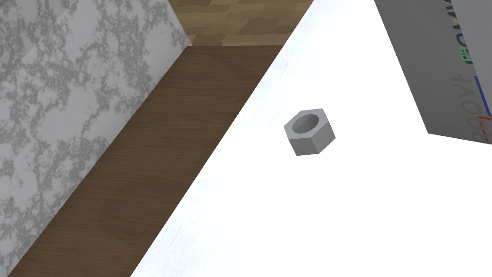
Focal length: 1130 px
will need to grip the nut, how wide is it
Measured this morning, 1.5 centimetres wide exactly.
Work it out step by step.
Actual span = 1.5 cm, as given
Answer: 1.5 cm
